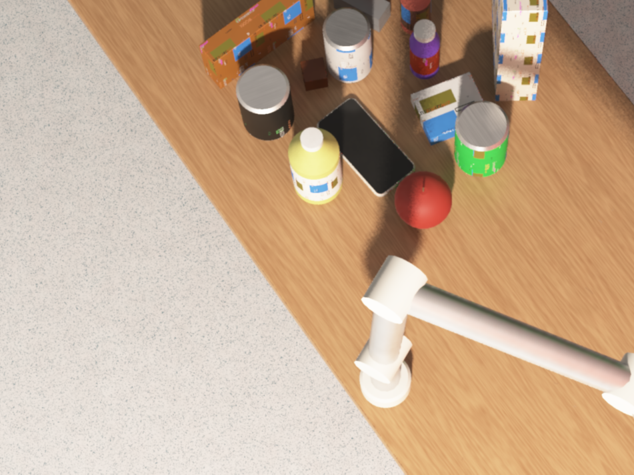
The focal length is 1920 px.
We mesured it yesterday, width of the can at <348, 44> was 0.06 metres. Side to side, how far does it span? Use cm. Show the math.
True size ≈ 6.0 cm (given)
So the width is 6.0 cm.
